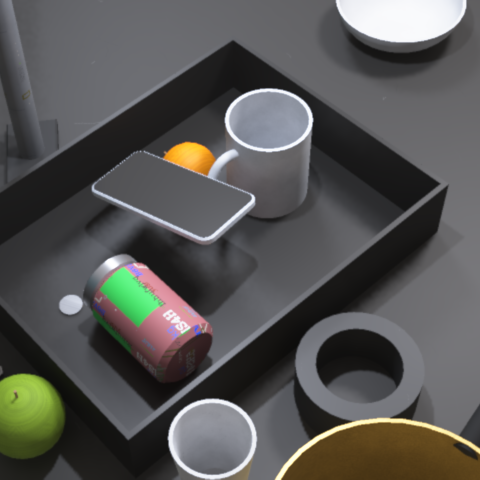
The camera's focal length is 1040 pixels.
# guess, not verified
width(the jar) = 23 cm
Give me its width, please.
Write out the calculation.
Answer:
Distance ≈ 94.9 cm
Opposite edges: (122, 343), (173, 291)
Size in the image = √((173 − 122)² + (343 − 291)²) = 73 px
Real size = distance × size in the image / focal length = 94.9 × 73 / 1040 = 6.7 cm
